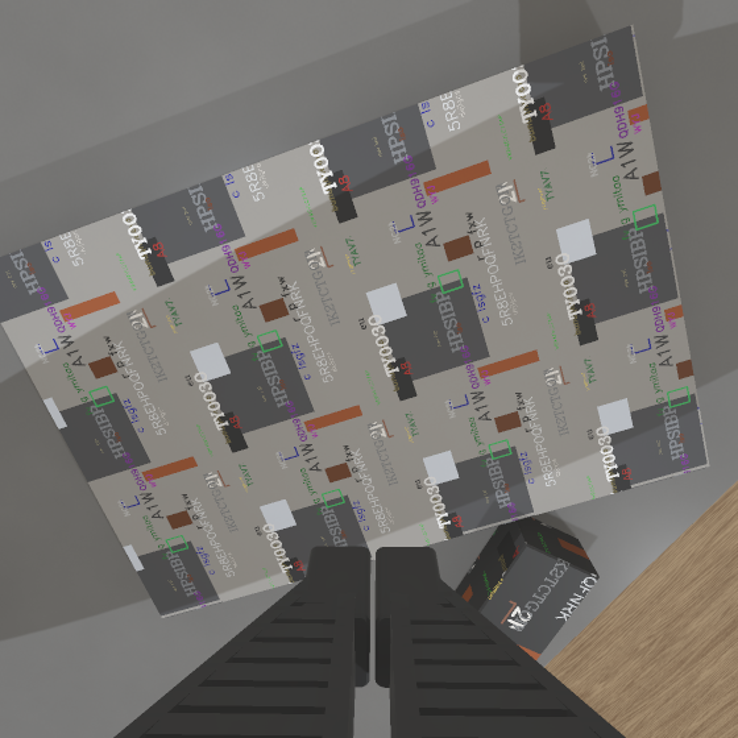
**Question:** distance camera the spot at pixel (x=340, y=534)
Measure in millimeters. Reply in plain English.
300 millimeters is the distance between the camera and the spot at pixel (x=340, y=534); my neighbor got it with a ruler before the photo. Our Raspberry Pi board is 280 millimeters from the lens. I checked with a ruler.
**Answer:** The answer is 300 millimetres.

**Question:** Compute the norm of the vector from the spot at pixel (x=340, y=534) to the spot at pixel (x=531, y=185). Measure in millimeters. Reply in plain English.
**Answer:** Straight line: 194 millimetres.

